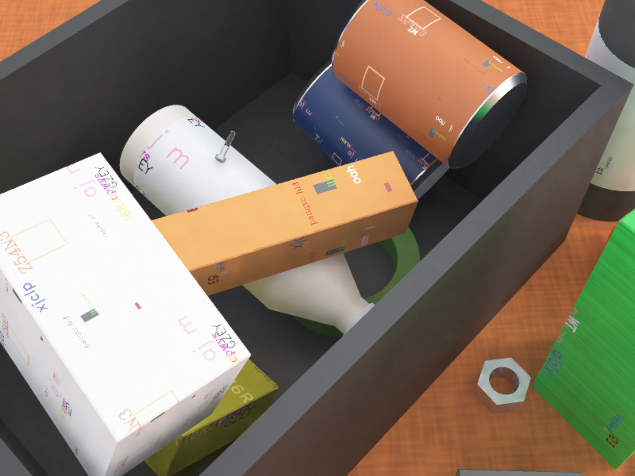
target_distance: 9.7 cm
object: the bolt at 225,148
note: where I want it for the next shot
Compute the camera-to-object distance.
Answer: About 52 cm.
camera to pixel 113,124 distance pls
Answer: About 57.7 cm.
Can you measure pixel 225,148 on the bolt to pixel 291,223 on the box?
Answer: About 9.6 cm.
